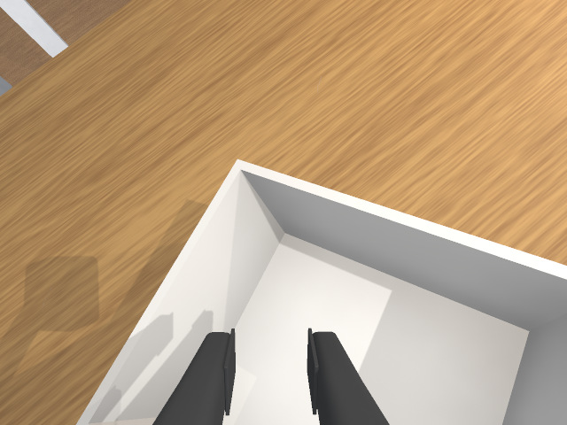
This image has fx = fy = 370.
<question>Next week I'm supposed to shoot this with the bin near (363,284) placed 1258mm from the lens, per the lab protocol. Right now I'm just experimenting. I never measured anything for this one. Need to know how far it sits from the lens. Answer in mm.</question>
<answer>Somewhere near 209mm.</answer>
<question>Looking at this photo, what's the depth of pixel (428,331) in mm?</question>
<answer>Roughly 190mm from the viewpoint.</answer>
